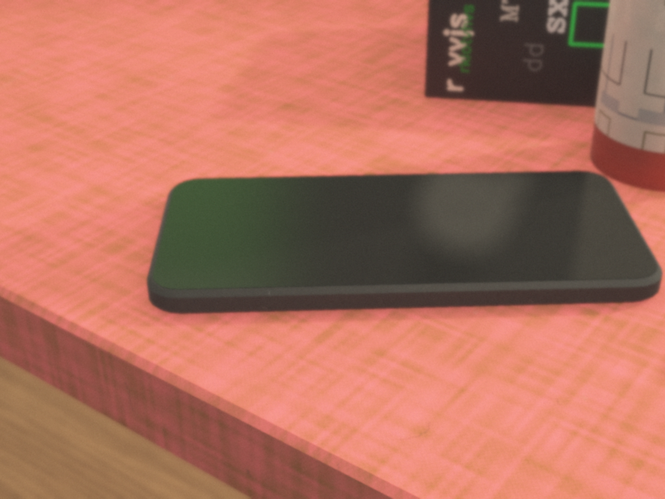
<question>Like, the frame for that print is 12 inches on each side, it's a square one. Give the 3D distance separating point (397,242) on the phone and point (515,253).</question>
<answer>1.4 inches.</answer>
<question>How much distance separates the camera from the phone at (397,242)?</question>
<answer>11.9 inches.</answer>
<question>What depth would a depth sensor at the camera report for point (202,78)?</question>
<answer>17.4 inches.</answer>
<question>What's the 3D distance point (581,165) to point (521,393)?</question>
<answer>5.4 inches.</answer>
